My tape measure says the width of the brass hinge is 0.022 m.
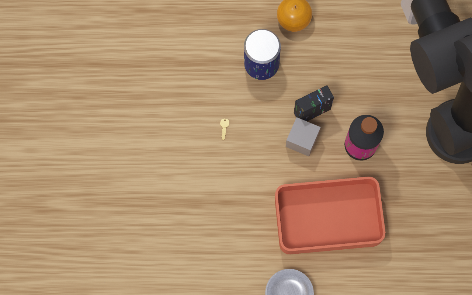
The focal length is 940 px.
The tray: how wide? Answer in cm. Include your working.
Distance from the camera: about 186.7 cm
Endpoints: (326, 180), (333, 250)
Size in pixels = sqrt((333 - 326)^2 + (250 - 180)^2) = 70 px
Actual size = distance from the camera * size in pixels / focal length = 186.7 * 70 / 940 = 13.9 cm
